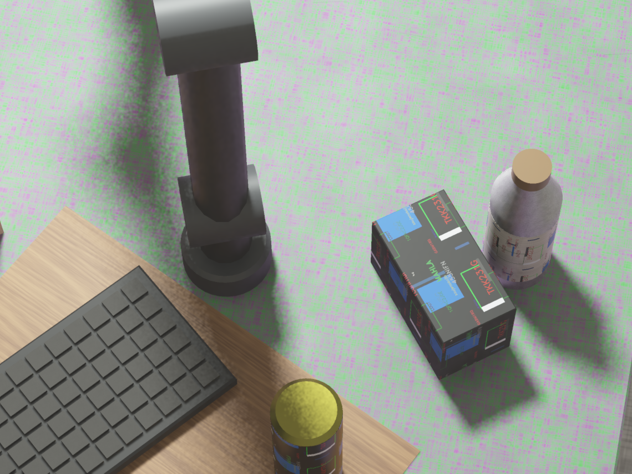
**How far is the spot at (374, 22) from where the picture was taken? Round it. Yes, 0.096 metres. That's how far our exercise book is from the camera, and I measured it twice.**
1.8 metres

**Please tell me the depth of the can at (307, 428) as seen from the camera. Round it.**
1.5 metres

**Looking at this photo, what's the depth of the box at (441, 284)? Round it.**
1.6 metres

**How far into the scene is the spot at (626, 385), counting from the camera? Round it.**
1.6 metres

